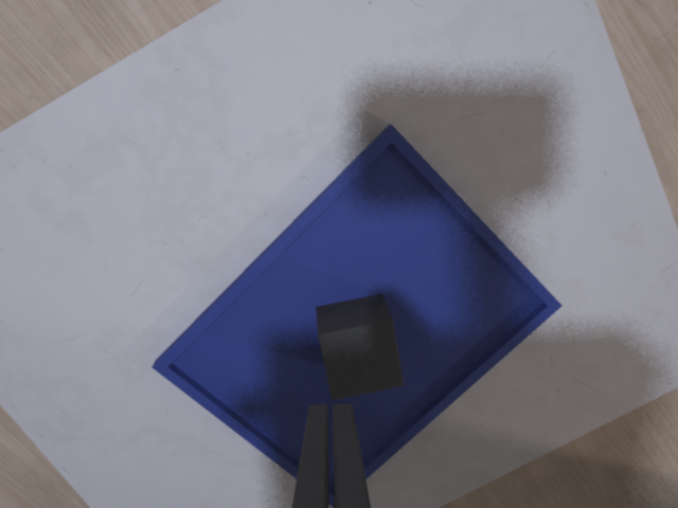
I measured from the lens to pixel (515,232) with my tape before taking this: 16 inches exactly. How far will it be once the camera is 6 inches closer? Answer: That comes to 10 inches.
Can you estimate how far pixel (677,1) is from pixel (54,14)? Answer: Straight line: 16 inches.
